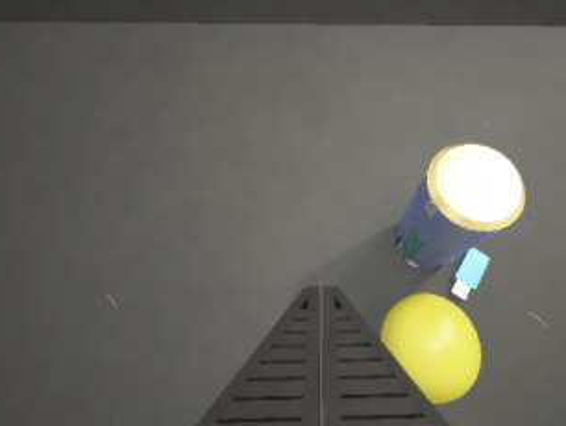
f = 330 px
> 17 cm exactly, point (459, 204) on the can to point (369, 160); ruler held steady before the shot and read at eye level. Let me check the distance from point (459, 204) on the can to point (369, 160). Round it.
17 cm
